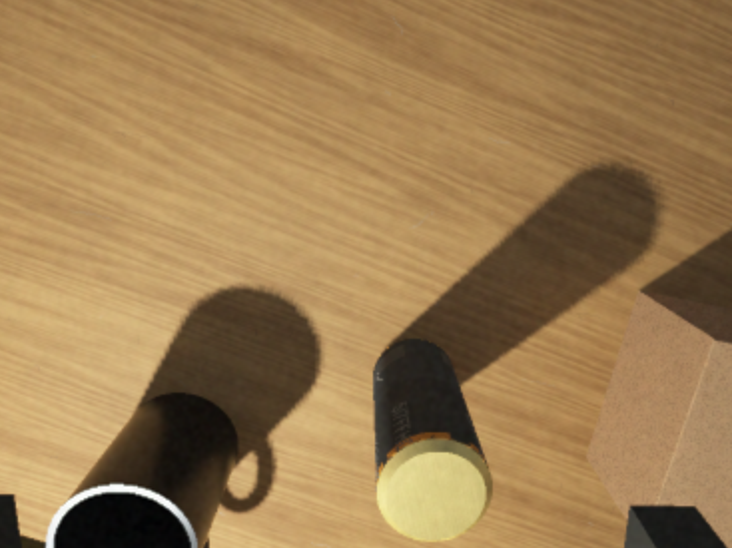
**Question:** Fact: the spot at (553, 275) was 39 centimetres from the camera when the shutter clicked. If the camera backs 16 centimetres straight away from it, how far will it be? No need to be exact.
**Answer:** 55 centimetres

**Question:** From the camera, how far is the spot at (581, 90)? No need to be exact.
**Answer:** around 36 centimetres

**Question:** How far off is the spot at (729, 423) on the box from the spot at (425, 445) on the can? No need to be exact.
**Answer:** around 17 centimetres

